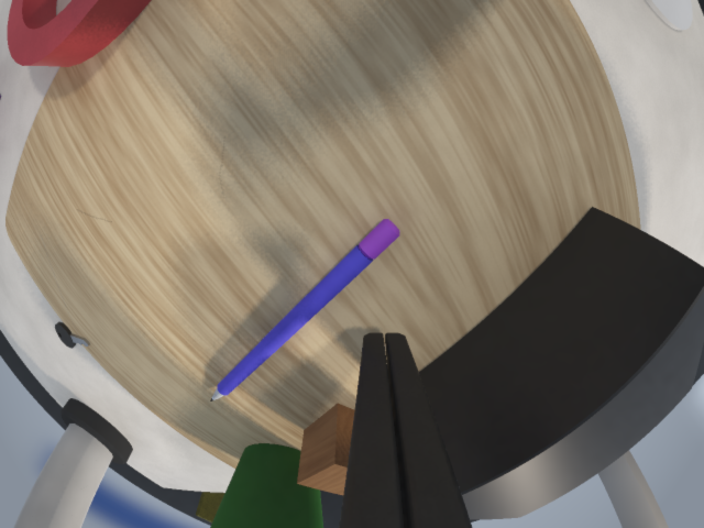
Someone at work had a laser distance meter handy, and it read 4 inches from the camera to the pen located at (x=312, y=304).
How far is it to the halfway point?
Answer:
That comes to 2 inches.
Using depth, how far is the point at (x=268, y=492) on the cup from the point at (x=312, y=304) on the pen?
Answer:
4.8 inches
